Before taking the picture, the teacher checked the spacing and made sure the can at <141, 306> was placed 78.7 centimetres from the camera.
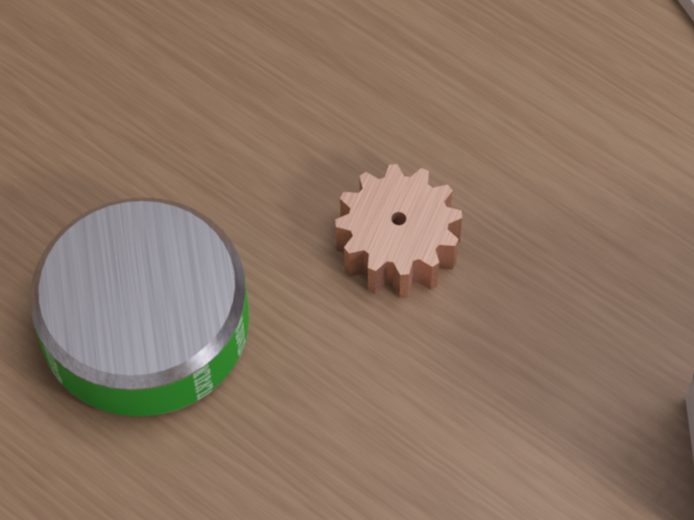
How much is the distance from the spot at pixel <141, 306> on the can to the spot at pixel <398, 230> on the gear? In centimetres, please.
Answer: 11.5 centimetres
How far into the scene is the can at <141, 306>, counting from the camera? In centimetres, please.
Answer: 78.7 centimetres
